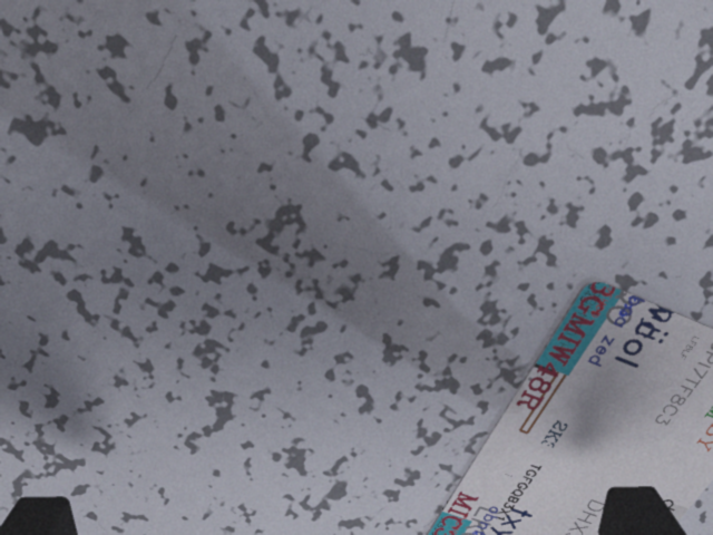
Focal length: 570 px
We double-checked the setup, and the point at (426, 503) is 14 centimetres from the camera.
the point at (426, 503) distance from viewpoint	14 centimetres.
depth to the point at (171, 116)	10.5 centimetres.
